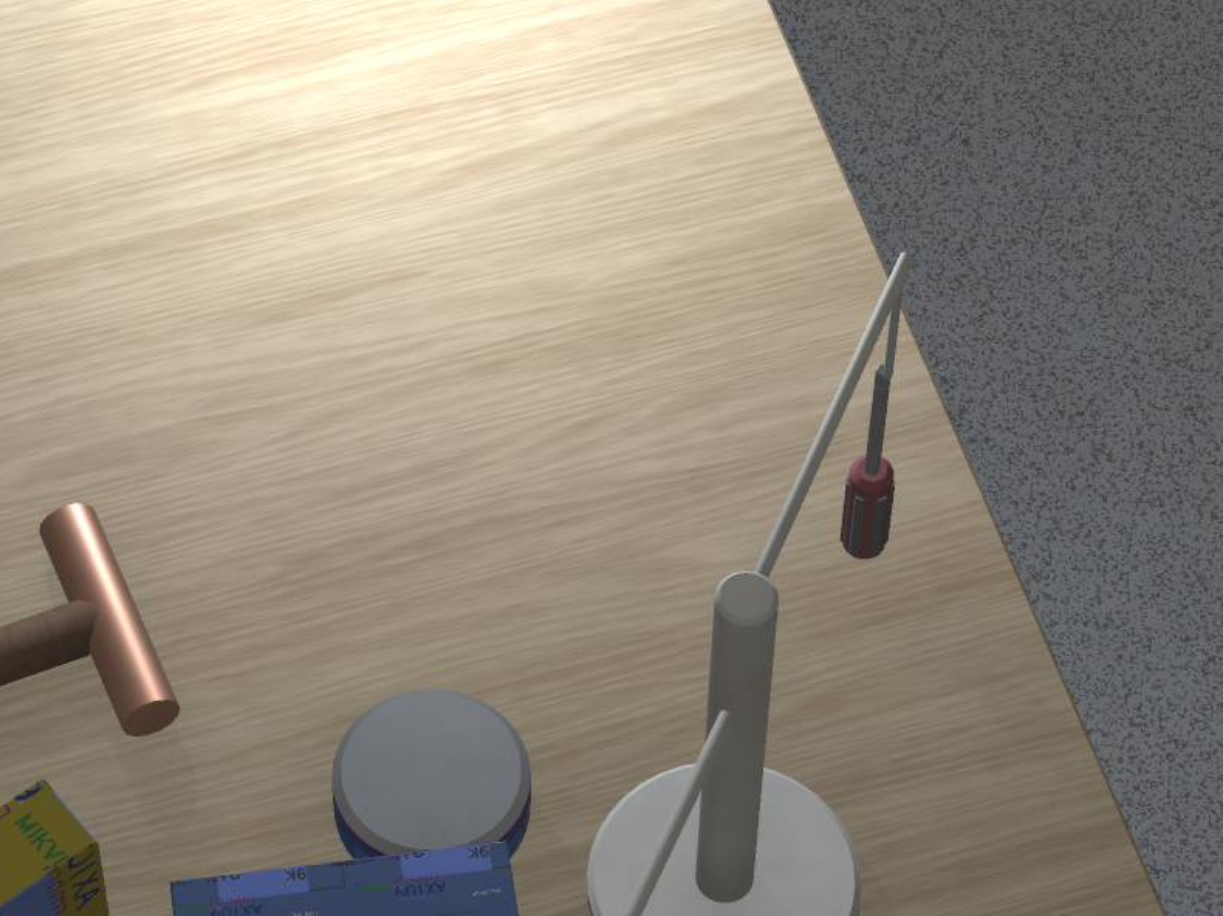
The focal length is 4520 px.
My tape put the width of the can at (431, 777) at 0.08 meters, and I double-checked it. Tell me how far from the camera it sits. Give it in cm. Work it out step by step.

Physical span ≈ 8.0 cm, as given
Opposite edges: (332, 773), (530, 773)
Span in pixels = 530 - 332 = 198 px
Distance = focal length × physical span / span in pixels = 4520 × 8.0 / 198 = 182.6 cm
